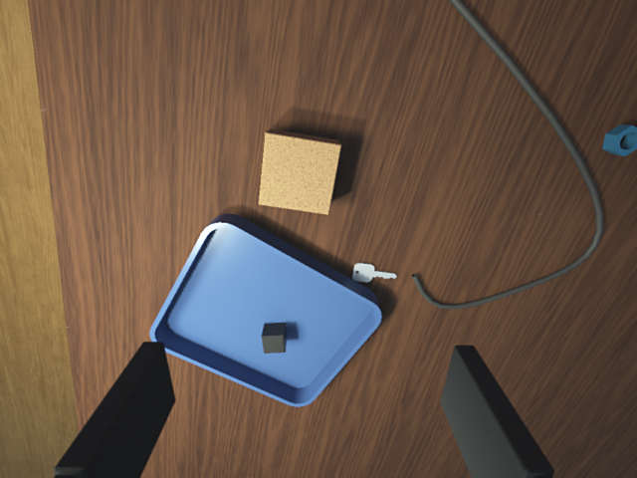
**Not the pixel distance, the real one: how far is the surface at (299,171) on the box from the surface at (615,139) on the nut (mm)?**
Approx. 310 mm

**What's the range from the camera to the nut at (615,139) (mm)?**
Approx. 316 mm

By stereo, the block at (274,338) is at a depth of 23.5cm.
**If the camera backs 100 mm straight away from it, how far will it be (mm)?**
335 mm

